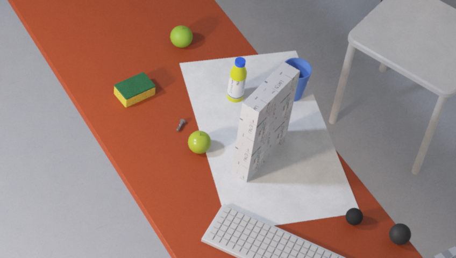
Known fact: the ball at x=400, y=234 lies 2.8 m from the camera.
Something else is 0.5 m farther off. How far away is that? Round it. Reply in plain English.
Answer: It works out to 3.3 m.
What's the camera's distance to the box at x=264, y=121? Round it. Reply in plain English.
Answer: The camera is separated from the box at x=264, y=121 by 2.8 m.
